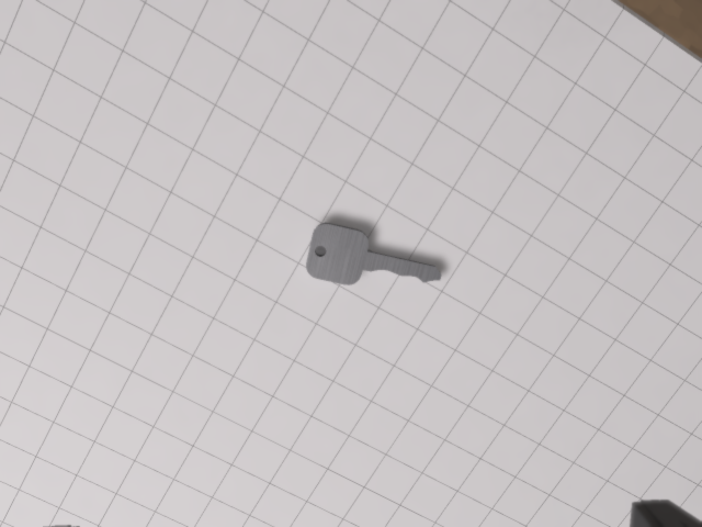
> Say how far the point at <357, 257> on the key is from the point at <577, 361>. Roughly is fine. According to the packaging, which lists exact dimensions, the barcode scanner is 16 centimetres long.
It's about 9 centimetres.
